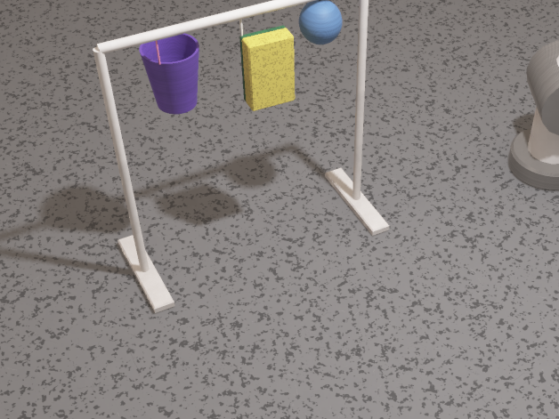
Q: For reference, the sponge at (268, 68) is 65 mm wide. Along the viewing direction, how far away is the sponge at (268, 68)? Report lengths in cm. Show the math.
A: Physical size = 6.5 cm (given)
Edges: (242, 70), (294, 66)
Apparent size = √((294 - 242)² + (70 - 66)²) = 52 px
Focal length ≈ 890 px
Distance from the camera = focal length · physical size / apparent size = 890 · 6.5 / 52 = 111.2 cm
